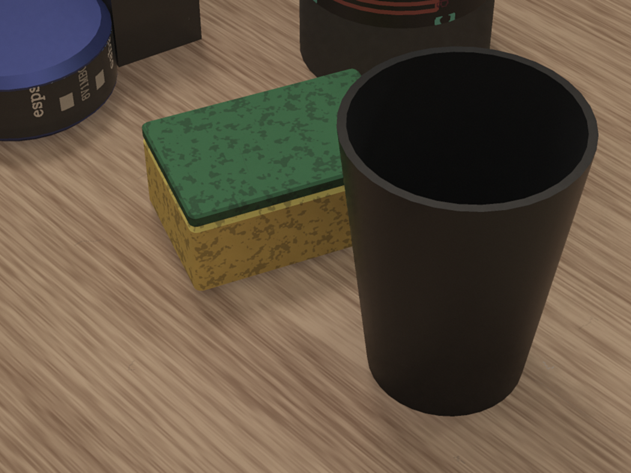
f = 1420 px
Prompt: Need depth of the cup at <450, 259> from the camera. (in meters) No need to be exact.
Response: 0.44 m.

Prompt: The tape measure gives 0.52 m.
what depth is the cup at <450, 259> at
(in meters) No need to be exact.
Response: 0.52 m.

